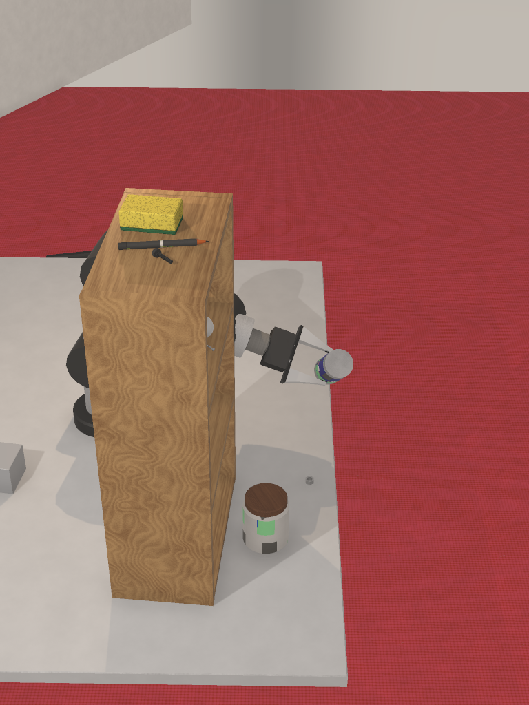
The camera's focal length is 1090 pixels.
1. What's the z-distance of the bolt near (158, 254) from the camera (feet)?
5.3 feet
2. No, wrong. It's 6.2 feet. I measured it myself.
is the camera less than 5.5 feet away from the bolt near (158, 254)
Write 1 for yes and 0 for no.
0
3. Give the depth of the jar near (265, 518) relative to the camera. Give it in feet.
7.4 feet
